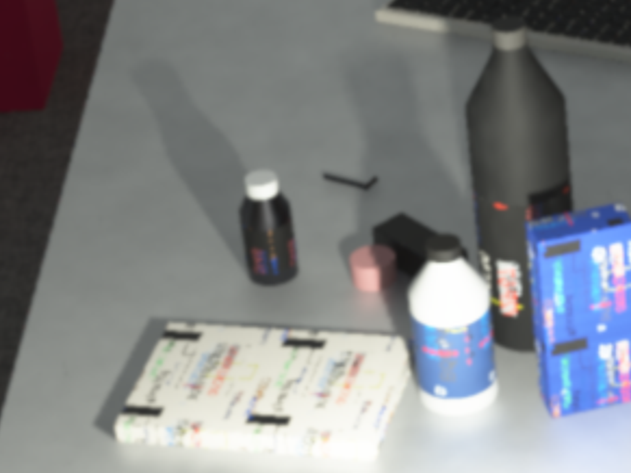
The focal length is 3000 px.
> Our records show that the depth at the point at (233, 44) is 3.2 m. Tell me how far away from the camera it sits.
The camera is 3.2 m from the point at (233, 44).
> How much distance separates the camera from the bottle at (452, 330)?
That's 2.54 m.
